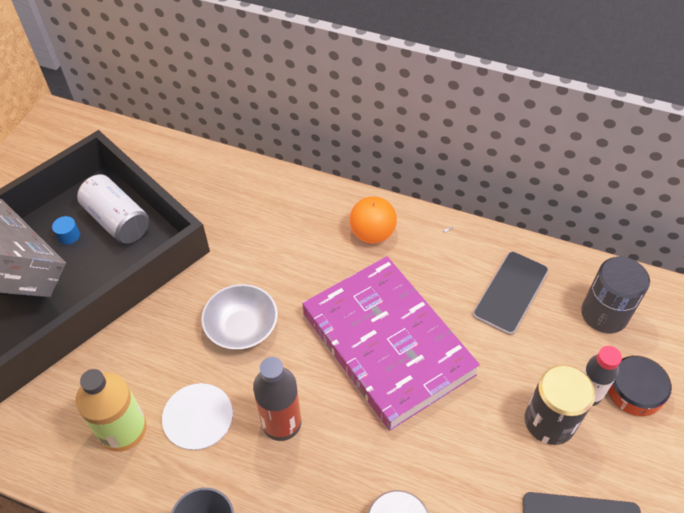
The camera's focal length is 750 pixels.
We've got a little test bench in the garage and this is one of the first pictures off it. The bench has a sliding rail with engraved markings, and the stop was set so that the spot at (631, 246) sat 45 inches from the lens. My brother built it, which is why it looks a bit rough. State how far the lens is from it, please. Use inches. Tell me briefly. 45 inches.
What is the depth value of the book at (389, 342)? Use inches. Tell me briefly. 37.7 inches from the camera.
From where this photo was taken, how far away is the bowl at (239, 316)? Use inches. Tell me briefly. Depth: 39.8 inches.
